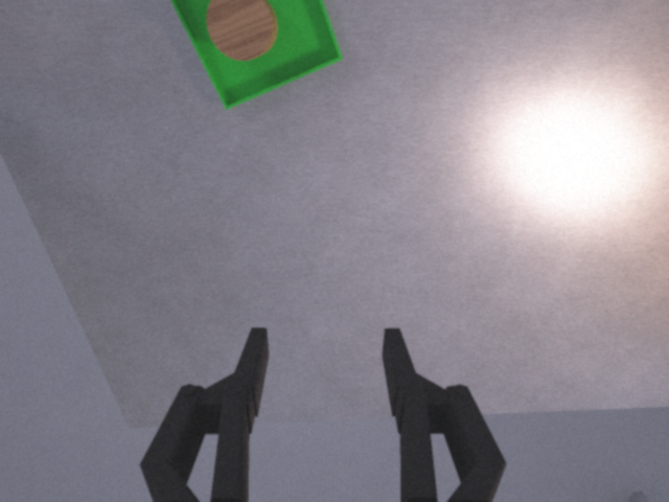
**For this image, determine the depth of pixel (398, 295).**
About 550 mm

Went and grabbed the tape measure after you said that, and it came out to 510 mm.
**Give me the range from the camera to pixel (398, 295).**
510 mm

